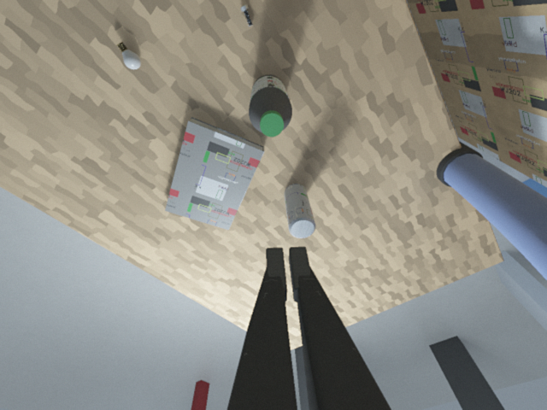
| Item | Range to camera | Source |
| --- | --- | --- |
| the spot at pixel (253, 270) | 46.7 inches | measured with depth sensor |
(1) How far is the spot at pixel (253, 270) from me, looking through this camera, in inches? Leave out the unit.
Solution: 46.7
